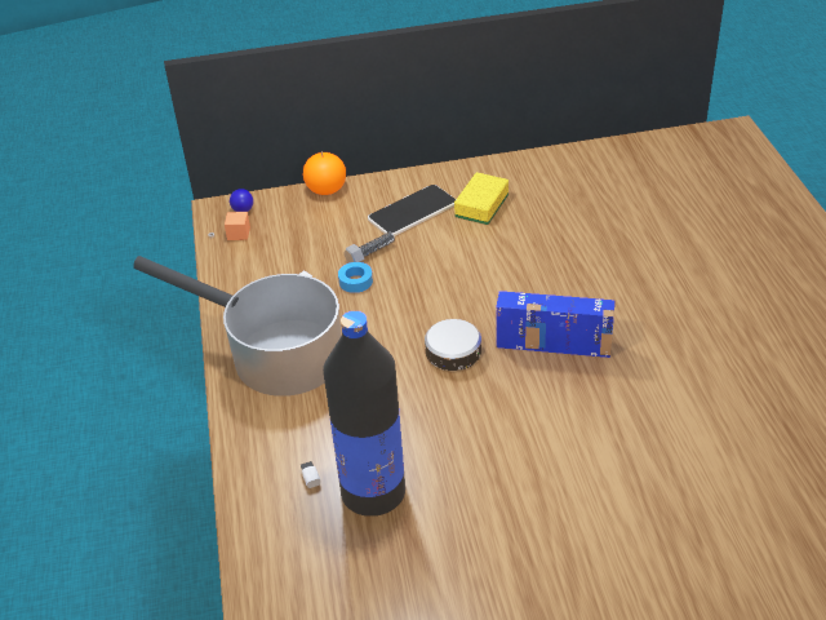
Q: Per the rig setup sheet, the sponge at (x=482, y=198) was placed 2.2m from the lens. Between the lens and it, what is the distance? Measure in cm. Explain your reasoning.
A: Depth = 220.0 cm (from the question)
Answer: 220.0 cm
